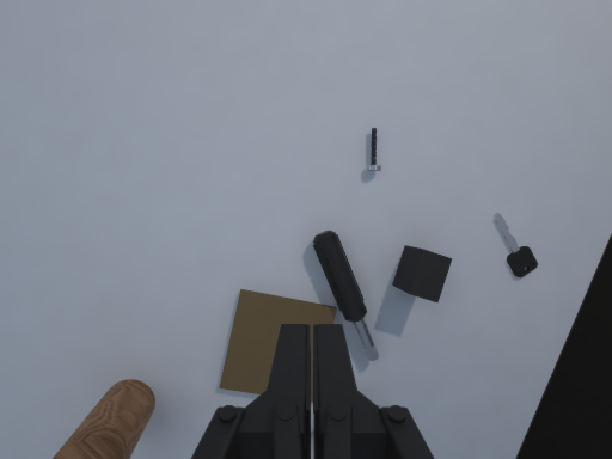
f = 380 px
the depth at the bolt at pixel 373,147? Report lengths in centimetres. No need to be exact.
It's about 26 cm away.
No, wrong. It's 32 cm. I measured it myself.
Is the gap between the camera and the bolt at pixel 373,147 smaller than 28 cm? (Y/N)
N
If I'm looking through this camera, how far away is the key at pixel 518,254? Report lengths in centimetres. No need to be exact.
35 cm.
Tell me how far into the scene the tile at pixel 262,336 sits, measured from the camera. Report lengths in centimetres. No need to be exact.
31 cm.
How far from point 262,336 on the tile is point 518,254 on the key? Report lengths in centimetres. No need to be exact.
Straight line: 24 cm.
